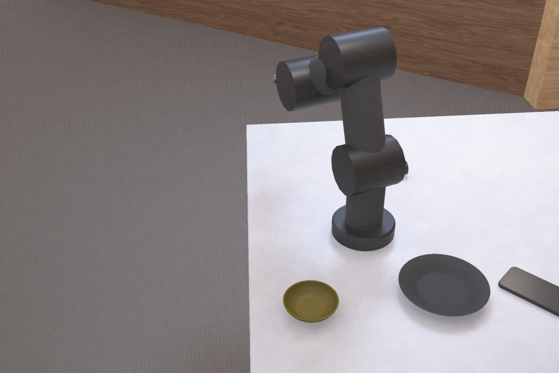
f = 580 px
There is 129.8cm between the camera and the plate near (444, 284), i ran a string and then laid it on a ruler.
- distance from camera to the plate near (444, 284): 129.8cm
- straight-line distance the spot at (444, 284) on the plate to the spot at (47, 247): 193cm
